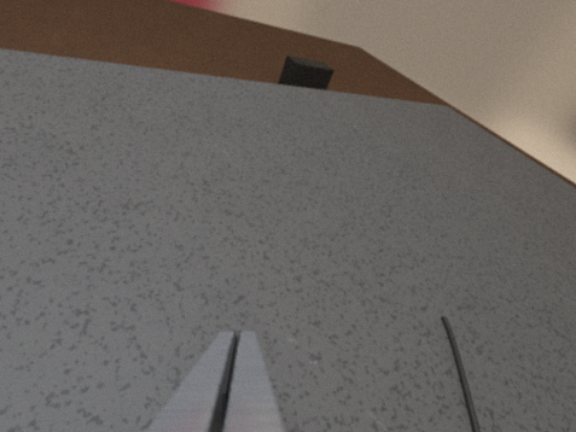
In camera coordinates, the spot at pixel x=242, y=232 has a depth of 21.9 centimeters.
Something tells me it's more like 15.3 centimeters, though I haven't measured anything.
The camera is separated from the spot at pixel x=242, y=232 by 21.9 centimeters.
